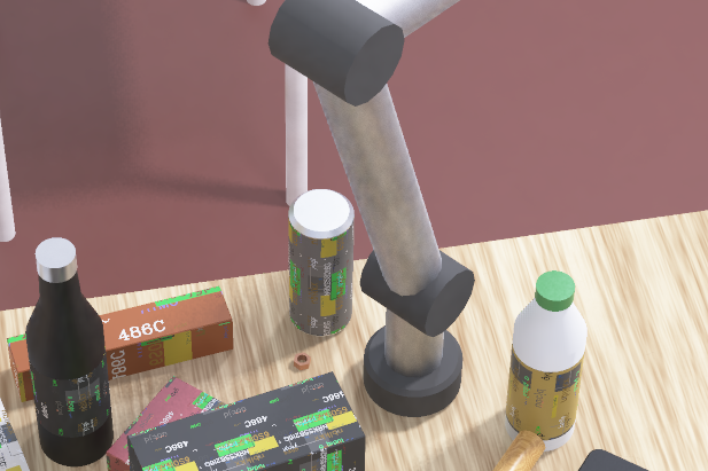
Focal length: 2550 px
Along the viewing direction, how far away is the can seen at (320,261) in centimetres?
206cm
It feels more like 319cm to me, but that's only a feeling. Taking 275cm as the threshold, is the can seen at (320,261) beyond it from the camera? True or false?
false
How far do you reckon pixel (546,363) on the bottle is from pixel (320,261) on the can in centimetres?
21cm
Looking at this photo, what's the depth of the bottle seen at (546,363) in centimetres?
198cm
